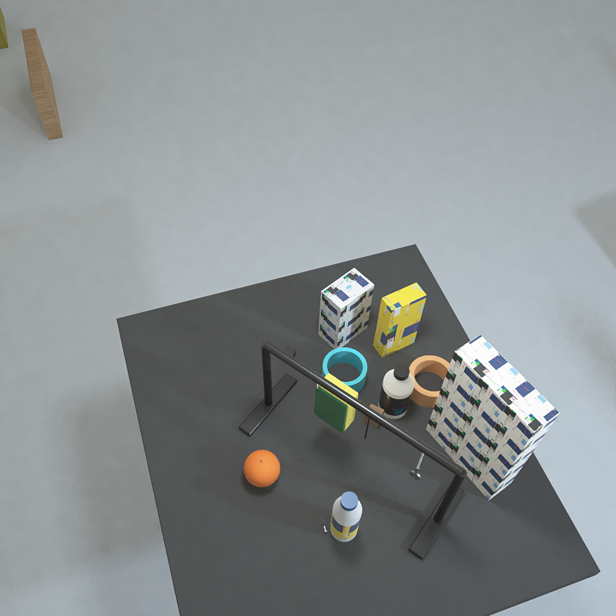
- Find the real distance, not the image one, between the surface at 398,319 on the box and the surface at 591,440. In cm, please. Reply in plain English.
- About 113.4 cm.
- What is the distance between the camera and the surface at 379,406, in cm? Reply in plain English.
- I'd estimate 143.4 cm.
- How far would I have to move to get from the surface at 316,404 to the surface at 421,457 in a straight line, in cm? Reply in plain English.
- Close to 22.6 cm.
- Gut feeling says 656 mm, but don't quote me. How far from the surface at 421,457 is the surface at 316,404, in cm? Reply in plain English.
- Looks like 22.6 cm.
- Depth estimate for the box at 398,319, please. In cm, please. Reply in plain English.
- Maybe 141.3 cm.
